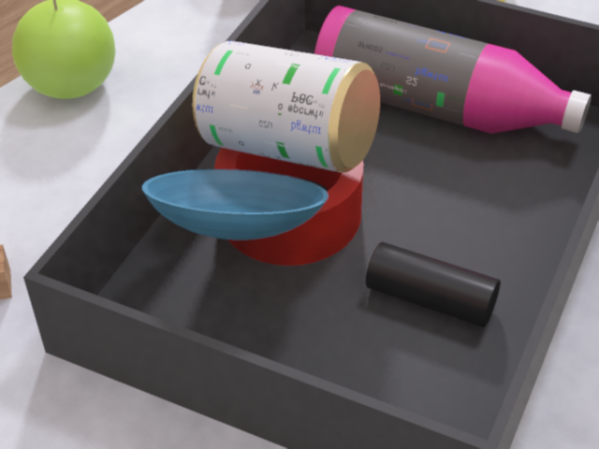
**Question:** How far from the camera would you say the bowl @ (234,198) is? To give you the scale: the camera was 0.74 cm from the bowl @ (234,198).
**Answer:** That 0.74 cm doesn't fit this picture. I'd estimate 0.741m.

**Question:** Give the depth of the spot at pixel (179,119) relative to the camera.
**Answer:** around 0.783m

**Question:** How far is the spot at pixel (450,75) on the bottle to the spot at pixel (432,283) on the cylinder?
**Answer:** around 0.19m

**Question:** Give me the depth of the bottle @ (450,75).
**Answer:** around 0.824m

